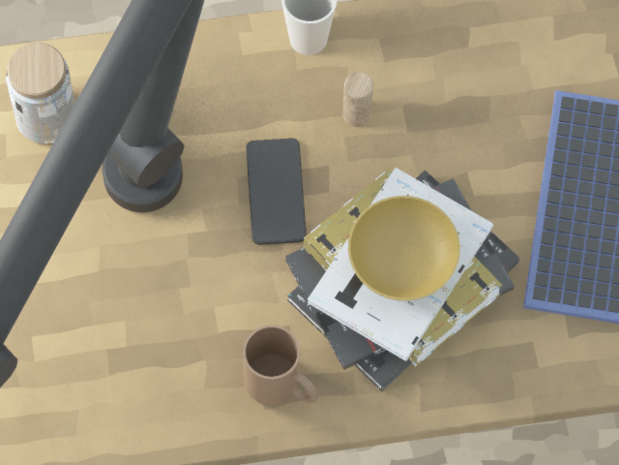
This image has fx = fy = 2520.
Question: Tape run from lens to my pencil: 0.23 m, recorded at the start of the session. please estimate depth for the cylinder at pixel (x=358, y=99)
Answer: Approximately 3.18 m.

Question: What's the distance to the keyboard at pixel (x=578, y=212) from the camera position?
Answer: Depth: 3.2 m.

